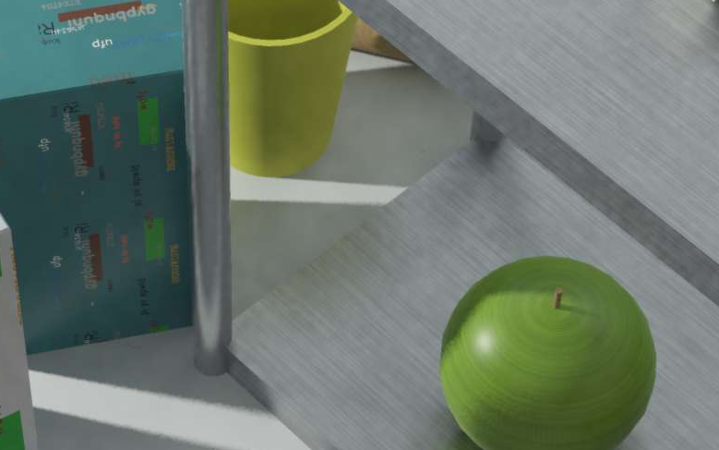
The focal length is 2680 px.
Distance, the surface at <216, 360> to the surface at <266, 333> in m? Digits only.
0.023
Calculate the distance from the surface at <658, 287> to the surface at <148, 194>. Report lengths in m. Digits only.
0.218
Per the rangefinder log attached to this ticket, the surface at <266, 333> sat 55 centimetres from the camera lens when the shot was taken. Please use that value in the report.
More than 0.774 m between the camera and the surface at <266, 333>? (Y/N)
N
